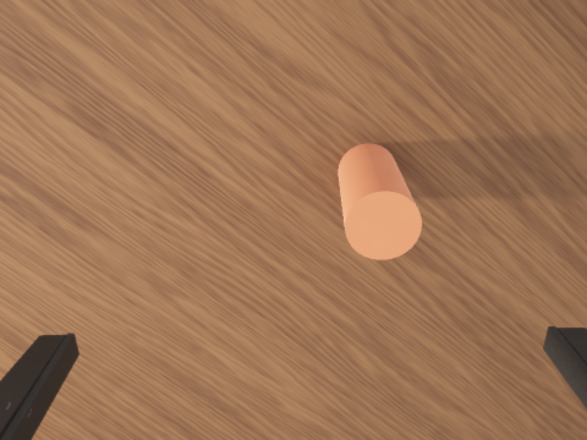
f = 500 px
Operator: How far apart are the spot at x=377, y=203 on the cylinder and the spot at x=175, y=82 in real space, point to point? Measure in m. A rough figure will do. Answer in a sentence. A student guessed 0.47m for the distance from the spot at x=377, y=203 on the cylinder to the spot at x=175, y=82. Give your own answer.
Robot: The 3D distance between the spot at x=377, y=203 on the cylinder and the spot at x=175, y=82 comes to 0.15m.
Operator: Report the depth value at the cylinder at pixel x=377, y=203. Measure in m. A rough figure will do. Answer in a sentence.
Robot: Seen from the camera, the cylinder at pixel x=377, y=203 lies at a depth of 0.25m.
